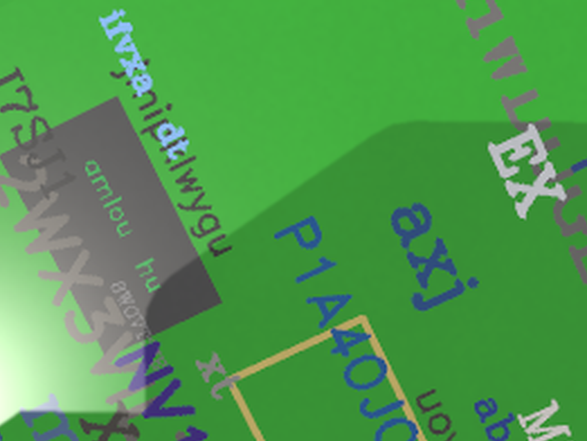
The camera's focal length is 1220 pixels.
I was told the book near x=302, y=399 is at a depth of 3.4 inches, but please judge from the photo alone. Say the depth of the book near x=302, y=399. approx. 4 inches
